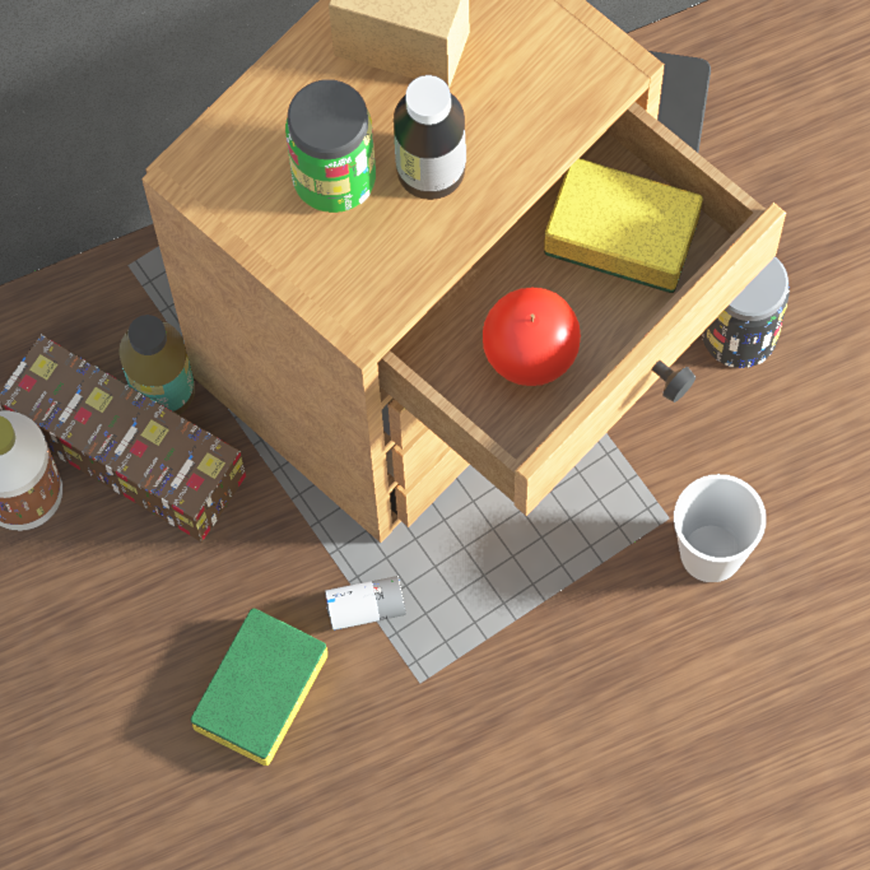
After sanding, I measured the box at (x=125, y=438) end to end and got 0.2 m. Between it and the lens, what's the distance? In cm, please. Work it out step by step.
Physical size = 20.0 cm, as given
Endpoints: (13, 373), (228, 501)
Size in the image = sqrt((228 - 13)^2 + (501 - 373)^2) = 250 px
Focal length: about 3040 px
Distance = focal length * physical size / size in the image = 3040 * 20.0 / 250 = 243.2 cm
